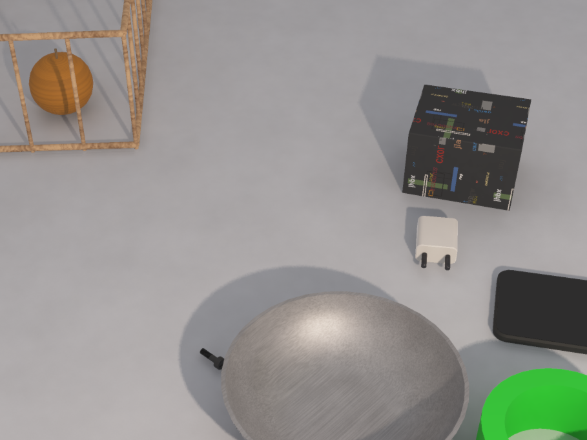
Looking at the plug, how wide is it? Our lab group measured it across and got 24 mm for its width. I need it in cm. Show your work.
Real size = 2.4 cm, as given
There's nothing to calculate: the width is 2.4 cm.
